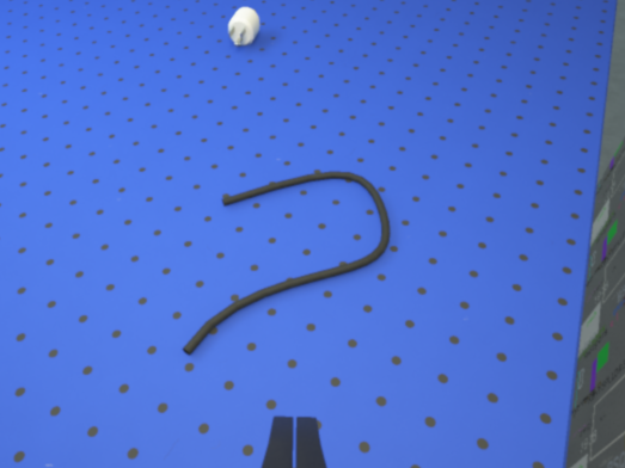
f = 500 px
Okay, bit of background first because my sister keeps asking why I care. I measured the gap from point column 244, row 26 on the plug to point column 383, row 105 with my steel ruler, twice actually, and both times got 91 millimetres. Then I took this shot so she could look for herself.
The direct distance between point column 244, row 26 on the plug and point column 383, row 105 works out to 91 millimetres.
